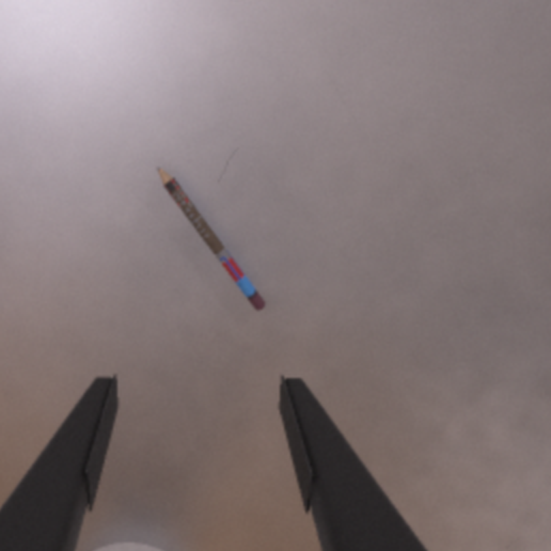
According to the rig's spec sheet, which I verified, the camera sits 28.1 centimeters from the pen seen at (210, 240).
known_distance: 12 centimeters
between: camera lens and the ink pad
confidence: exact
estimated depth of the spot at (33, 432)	32.6 centimeters
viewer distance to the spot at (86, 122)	24.6 centimeters
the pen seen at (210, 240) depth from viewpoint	28.1 centimeters
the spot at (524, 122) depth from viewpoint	29.4 centimeters
